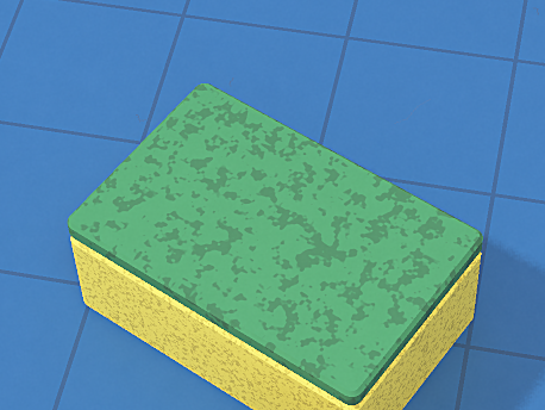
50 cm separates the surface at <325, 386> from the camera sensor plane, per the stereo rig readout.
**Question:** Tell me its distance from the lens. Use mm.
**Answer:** 500 millimetres.

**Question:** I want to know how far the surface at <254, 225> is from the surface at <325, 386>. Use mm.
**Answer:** 61 millimetres.

